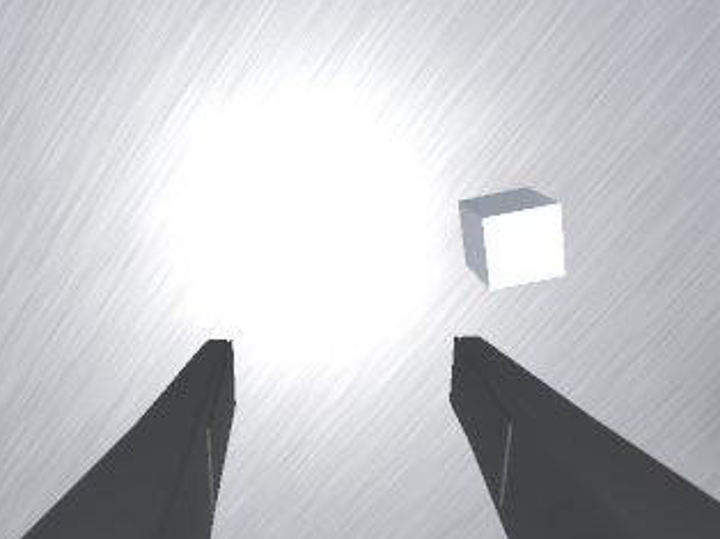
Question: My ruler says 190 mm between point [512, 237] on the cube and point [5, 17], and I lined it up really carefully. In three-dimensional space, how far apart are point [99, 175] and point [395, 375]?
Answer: about 145 mm

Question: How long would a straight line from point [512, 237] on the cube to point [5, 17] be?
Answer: 190 mm

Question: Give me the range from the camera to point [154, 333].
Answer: about 210 mm

